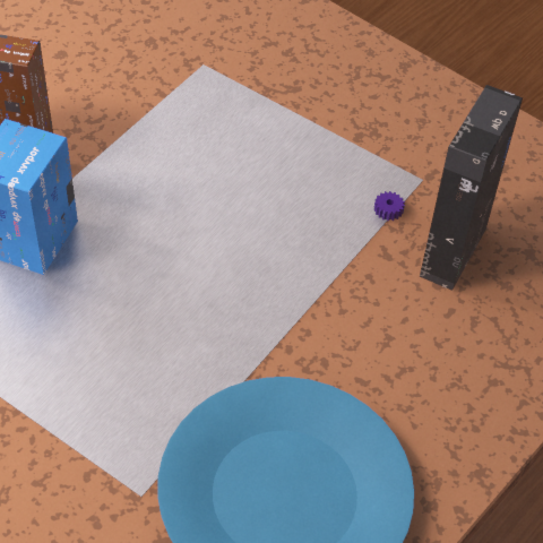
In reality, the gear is 0.03 m wide.
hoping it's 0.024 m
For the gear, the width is 0.03 m.
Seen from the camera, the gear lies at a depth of 1.204 m.
